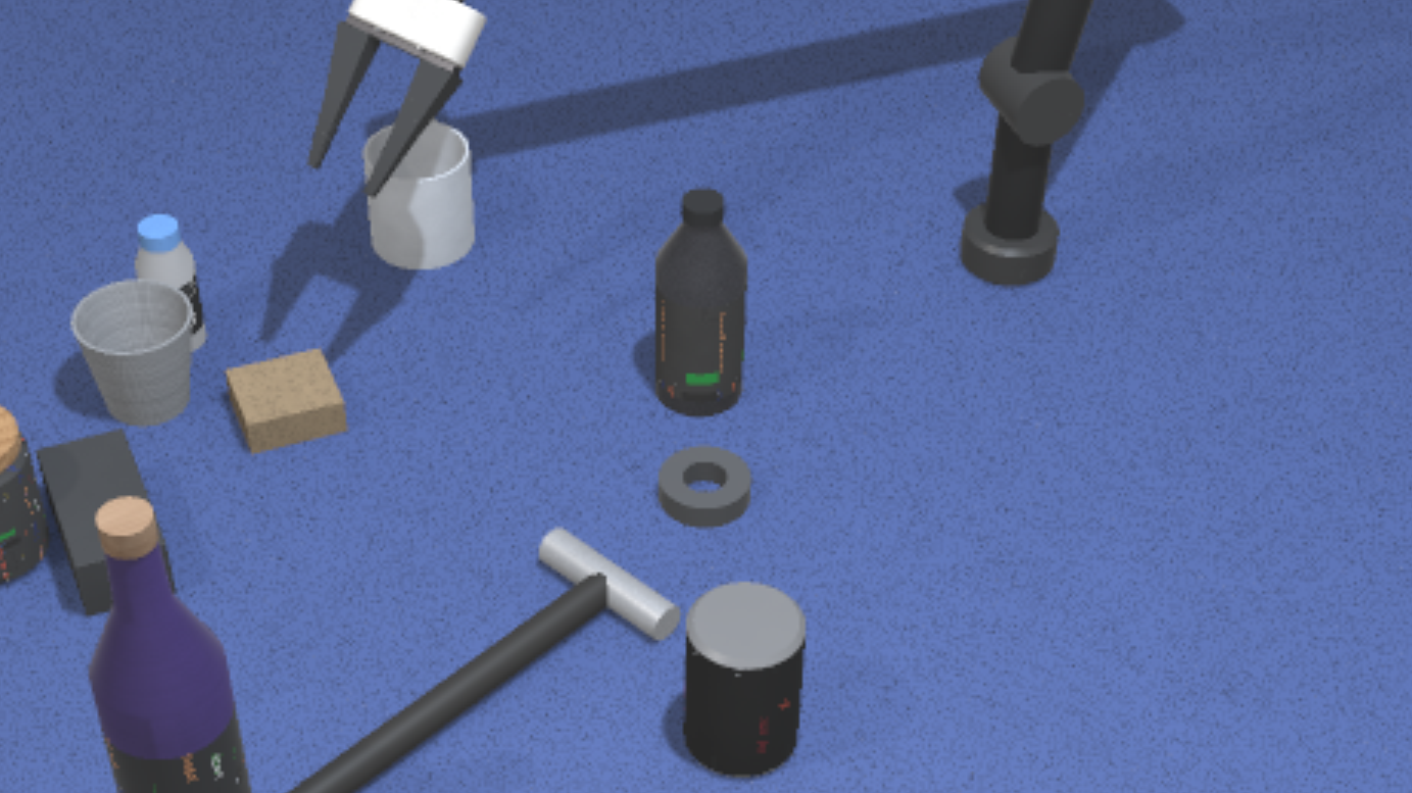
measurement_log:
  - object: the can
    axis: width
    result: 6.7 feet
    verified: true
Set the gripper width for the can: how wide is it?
It looks closer to 0.2 feet, so I'd double-check that 6.7 feet.

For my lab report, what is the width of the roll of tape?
0.2 feet.

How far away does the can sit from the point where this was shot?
4.6 feet.

